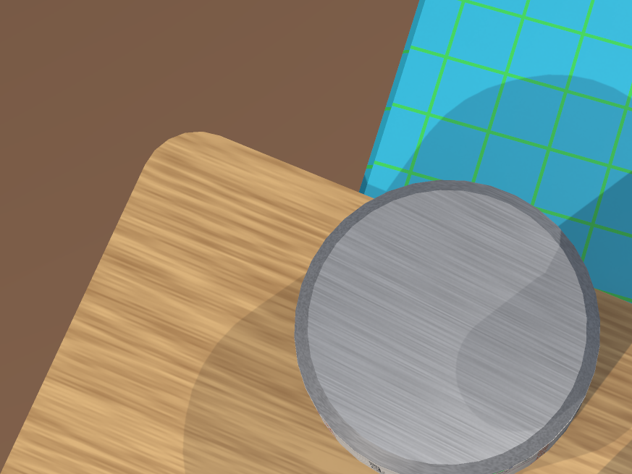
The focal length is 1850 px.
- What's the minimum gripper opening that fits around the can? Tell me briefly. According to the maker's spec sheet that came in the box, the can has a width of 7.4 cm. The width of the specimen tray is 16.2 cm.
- 7.4 cm, going by the figure you gave.
